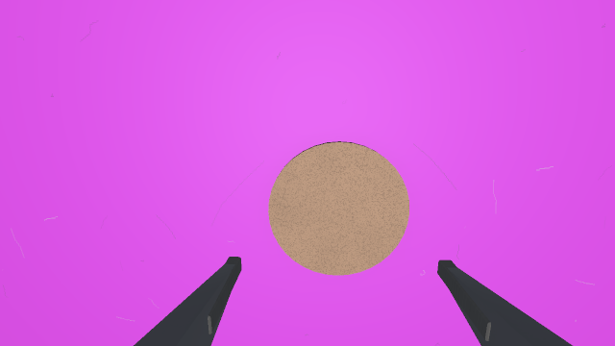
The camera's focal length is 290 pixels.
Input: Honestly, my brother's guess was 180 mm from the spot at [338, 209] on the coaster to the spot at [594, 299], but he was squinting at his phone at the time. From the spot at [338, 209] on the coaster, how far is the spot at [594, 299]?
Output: 184 mm
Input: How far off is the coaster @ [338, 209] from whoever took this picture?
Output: 180 mm
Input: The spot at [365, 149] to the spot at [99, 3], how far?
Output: 172 mm
